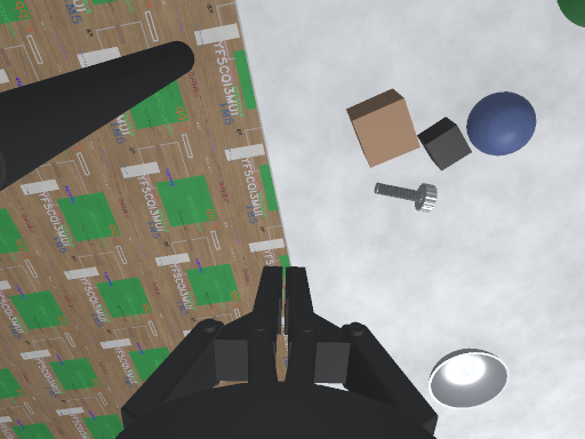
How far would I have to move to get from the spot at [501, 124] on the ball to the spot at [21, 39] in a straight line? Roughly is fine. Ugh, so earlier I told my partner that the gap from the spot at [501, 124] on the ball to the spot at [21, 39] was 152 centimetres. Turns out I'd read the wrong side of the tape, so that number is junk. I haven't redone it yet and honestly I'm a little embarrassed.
roughly 131 centimetres
